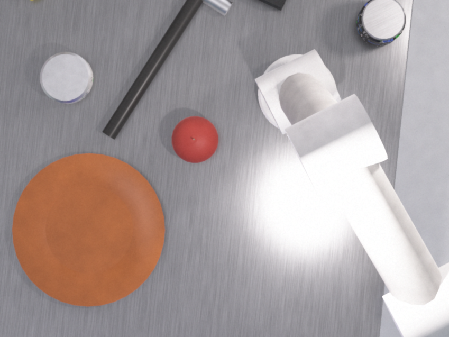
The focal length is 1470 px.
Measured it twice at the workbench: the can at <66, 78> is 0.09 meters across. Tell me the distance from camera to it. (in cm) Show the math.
Real size = 9.0 cm (as stated)
Endpoints: (39, 77), (92, 77)
Apparent size = 92 − 39 = 53 px
Distance from the camera = focal length × real size ÷ apparent size = 1470 × 9.0 ÷ 53 = 249.6 cm
